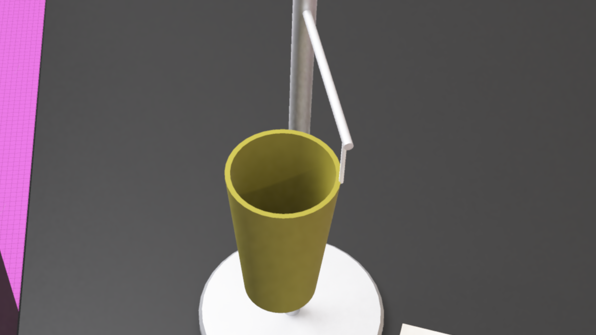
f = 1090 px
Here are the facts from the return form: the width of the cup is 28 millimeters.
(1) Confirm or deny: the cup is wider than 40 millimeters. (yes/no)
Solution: No
